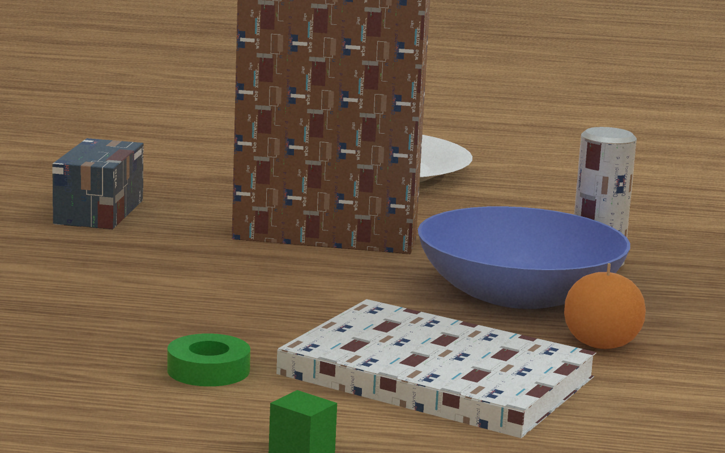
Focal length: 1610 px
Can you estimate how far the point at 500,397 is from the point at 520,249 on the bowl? 14.9 inches
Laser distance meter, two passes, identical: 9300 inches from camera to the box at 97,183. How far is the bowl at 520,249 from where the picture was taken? 61.3 inches
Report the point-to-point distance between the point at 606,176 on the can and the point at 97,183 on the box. 19.8 inches
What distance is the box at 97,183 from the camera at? It looks closer to 63.4 inches, so I'd double-check that 9300 inches.
